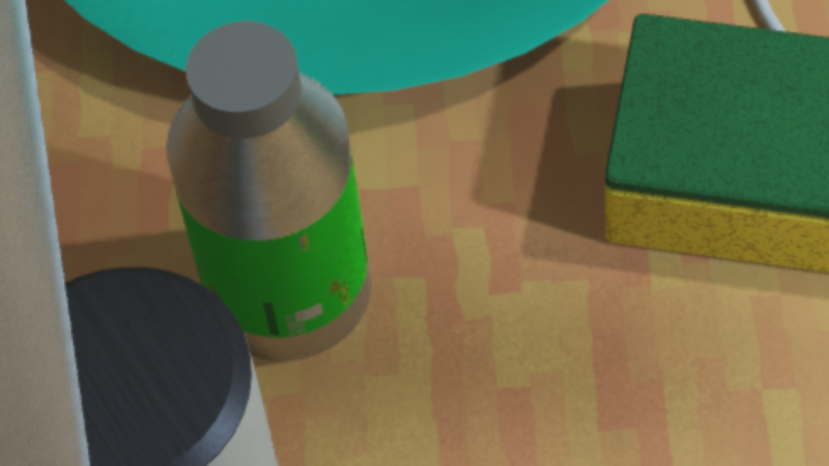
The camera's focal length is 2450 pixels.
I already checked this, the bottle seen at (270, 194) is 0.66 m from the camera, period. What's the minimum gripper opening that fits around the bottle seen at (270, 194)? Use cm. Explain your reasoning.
Distance from the camera = 66.0 cm (from the question)
Edges: (182, 211), (353, 169)
Span in the image = sqrt((353 - 182)^2 + (211 - 169)^2) = 176 px
Physical span = distance from the camera * span in the image / focal length = 66.0 * 176 / 2450 = 4.7 cm
